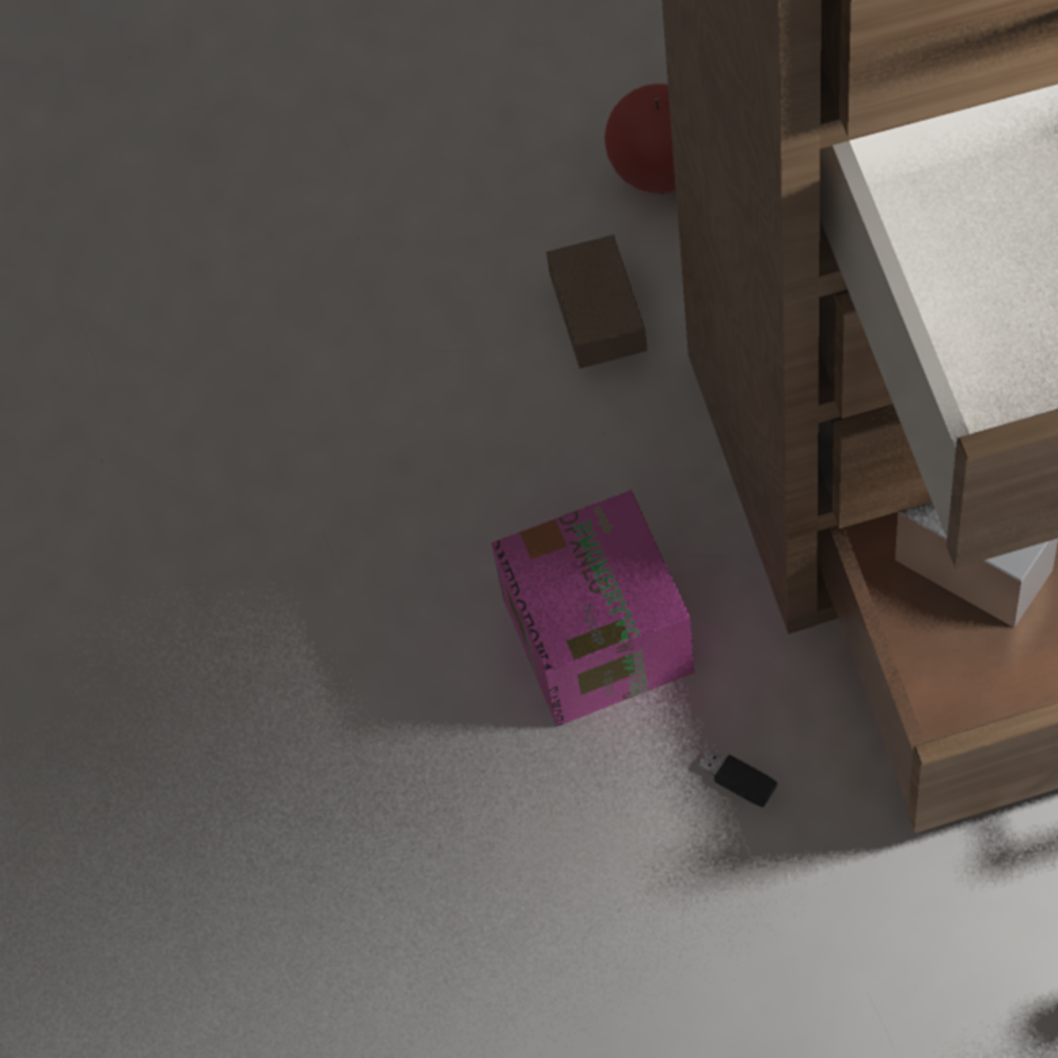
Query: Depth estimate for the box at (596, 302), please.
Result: Roughly 1.7 m
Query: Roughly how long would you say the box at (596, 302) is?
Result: Roughly 0.08 m
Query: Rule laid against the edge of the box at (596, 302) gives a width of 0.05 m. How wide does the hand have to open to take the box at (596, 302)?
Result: 0.05 m
